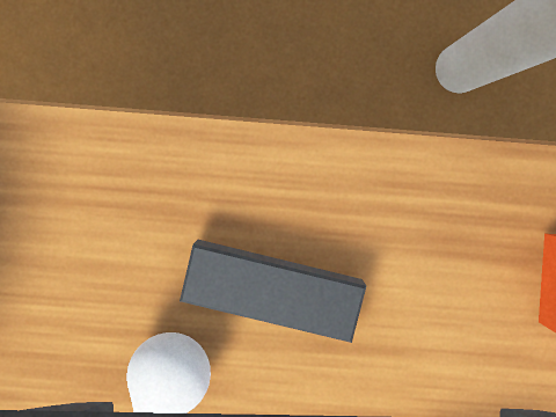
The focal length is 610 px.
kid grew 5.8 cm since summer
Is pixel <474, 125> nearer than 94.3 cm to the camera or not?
No
